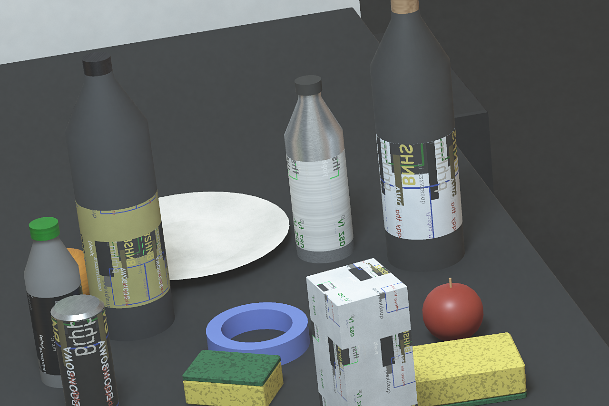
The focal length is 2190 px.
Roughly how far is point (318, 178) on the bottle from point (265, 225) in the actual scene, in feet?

My estimate is 0.5ft.

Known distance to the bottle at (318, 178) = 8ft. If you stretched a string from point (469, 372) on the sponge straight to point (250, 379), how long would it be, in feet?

I get 0.7ft.

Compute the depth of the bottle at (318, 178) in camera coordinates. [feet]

The depth is 8ft.

